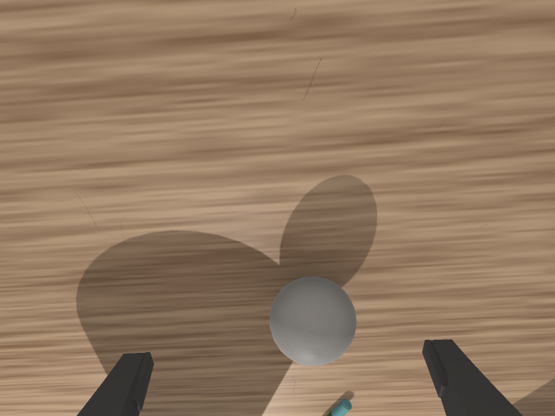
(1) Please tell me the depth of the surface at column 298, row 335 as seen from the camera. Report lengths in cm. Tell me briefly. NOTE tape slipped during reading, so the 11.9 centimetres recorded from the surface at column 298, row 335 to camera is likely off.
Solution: That's 17.6 cm.
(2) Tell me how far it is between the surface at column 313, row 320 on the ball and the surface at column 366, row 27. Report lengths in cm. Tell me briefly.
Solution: Around 11.4 cm.
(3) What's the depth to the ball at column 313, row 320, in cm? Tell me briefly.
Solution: About 17.5 cm.
